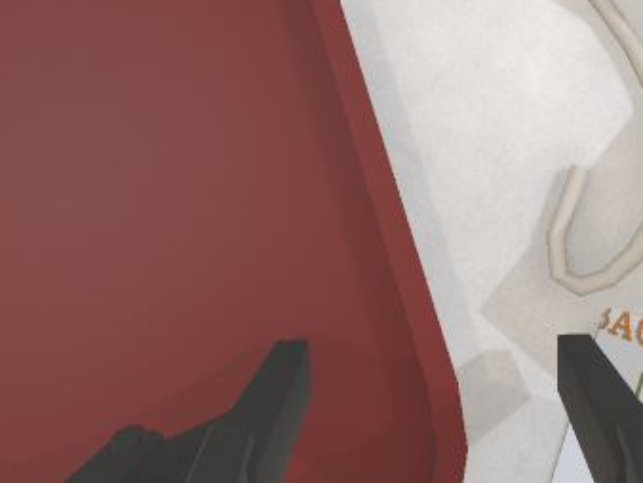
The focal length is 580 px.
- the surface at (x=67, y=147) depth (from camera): 5.6 inches
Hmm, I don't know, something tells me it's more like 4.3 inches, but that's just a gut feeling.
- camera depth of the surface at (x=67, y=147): 5.6 inches
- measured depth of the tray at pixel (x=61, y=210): 5.6 inches
